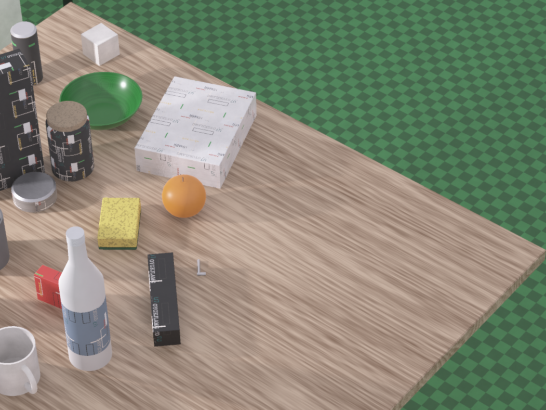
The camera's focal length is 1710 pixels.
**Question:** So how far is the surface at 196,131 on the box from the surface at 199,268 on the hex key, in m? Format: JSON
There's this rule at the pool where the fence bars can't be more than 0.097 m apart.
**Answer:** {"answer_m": 0.3}

